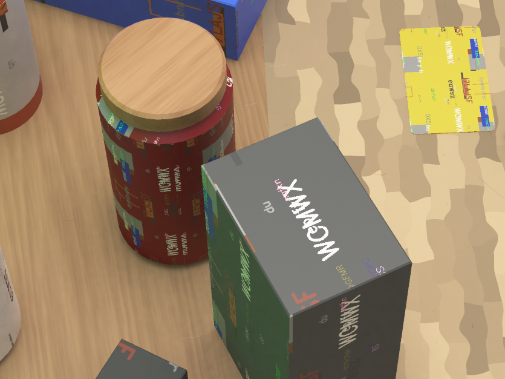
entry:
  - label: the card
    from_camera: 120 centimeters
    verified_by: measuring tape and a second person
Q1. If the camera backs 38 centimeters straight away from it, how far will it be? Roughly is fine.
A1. 158 centimeters

